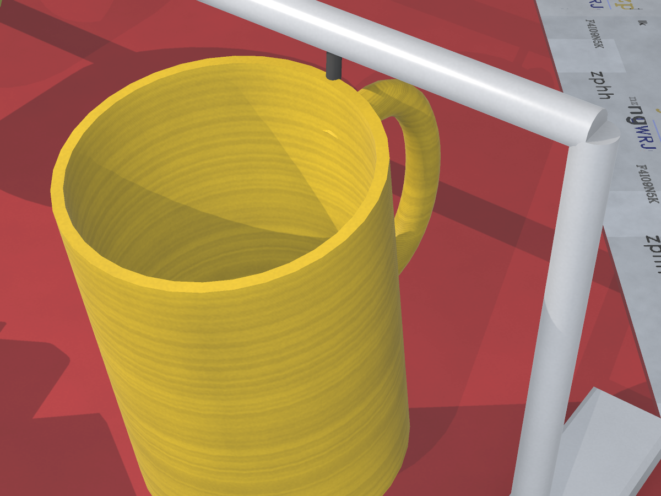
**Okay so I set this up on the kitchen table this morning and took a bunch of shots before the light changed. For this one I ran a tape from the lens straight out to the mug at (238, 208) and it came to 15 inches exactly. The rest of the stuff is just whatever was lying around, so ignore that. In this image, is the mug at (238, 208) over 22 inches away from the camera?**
no

